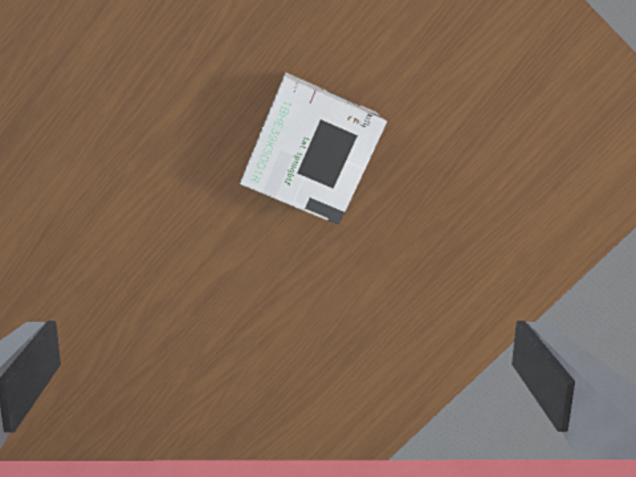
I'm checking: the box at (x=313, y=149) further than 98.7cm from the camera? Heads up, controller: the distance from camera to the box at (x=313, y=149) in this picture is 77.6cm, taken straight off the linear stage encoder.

no

